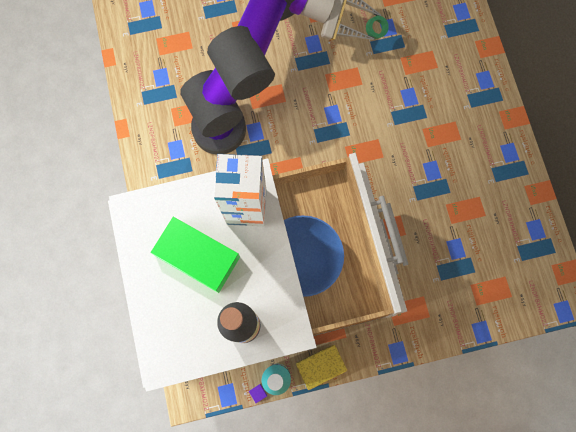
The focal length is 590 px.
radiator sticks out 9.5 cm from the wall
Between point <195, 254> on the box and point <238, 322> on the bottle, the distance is 24.5 cm.
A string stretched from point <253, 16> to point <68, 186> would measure 122.1 cm.
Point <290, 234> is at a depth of 113.5 cm.
